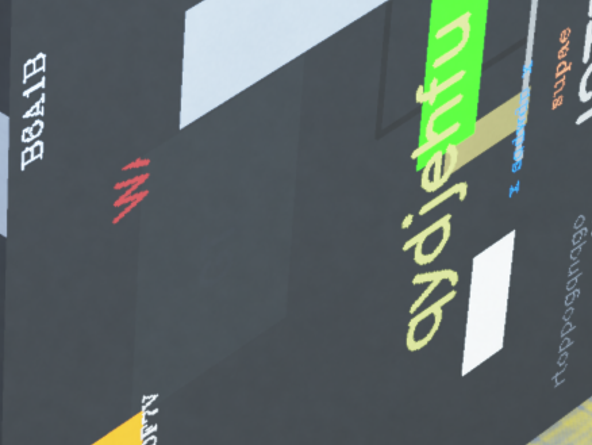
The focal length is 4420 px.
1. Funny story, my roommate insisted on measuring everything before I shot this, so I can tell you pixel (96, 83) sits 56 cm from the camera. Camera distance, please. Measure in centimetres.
56 cm
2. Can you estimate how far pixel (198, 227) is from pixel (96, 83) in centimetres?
4.1 cm
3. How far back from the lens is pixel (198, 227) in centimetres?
59.5 cm
